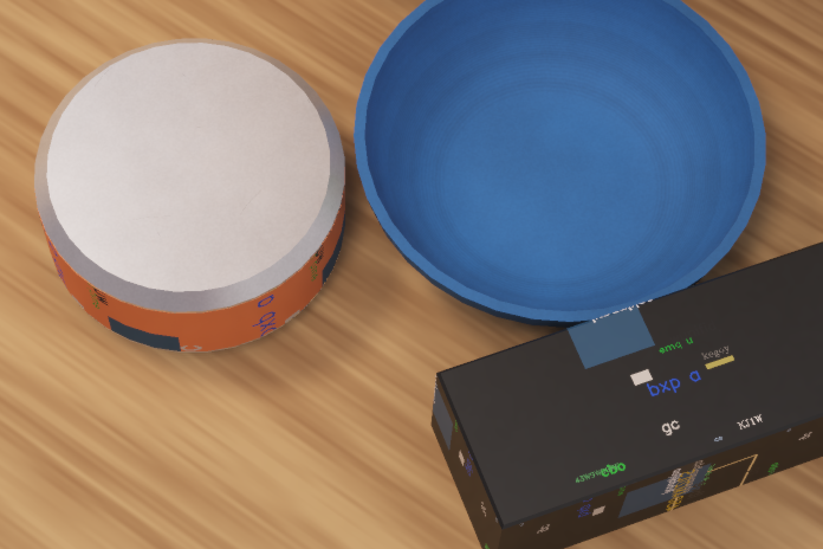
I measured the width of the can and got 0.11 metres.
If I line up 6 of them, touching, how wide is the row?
0.66 metres.
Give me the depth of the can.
0.718 metres.
